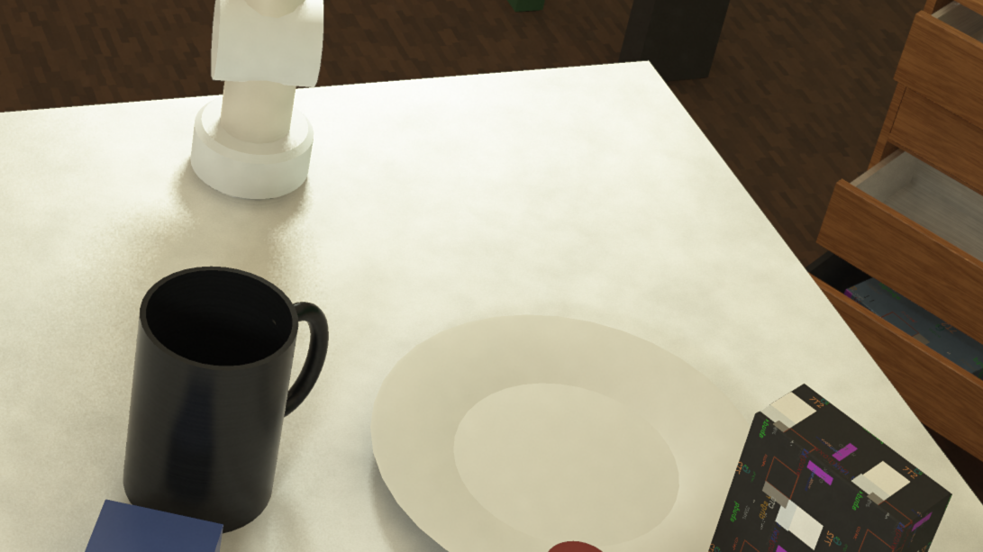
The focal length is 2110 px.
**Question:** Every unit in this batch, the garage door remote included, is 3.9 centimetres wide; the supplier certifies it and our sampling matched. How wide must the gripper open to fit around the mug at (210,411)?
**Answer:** Probably around 7.8 centimetres.

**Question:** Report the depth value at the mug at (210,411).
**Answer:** It's roughly 102.3 centimetres from the lens.

